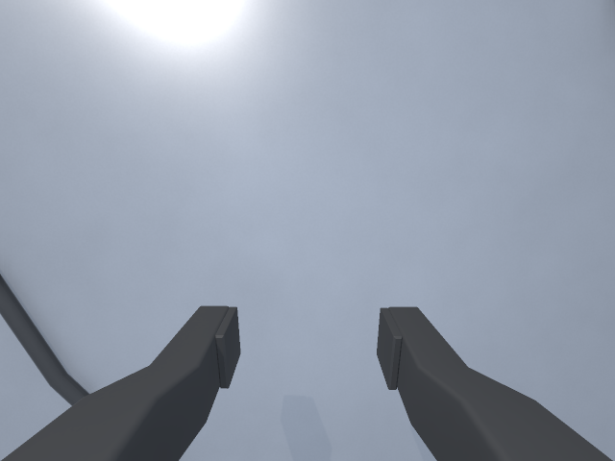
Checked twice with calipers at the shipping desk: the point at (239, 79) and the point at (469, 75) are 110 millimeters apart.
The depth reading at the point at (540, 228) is 144 millimeters.
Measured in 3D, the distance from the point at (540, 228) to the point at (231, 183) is 160 millimeters.
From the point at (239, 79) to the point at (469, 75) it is 110 millimeters.
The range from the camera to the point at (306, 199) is 136 millimeters.
